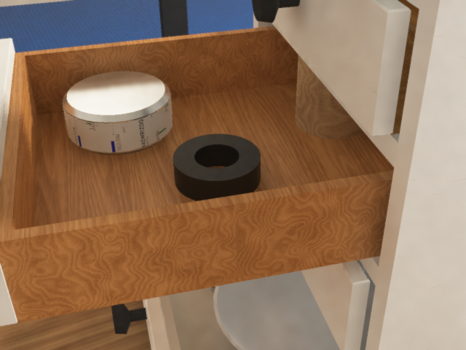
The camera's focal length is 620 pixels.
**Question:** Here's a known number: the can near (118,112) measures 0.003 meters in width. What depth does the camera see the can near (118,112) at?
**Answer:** Approximately 0.462 meters.

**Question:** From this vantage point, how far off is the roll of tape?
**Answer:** Approximately 0.459 meters.

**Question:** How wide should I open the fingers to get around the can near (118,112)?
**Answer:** It looks closer to 0.081 meters, so I'd double-check that 0.003 meters.

